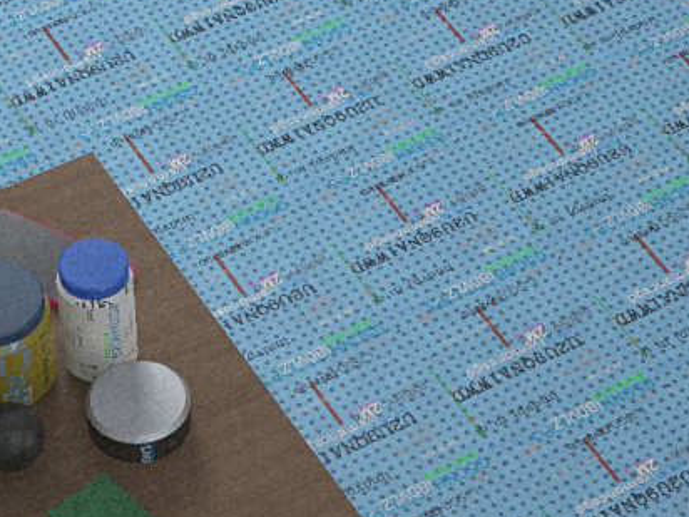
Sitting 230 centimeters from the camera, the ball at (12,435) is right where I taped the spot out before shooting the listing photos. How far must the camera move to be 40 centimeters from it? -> 190 centimeters
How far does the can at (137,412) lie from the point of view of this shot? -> Roughly 234 centimeters
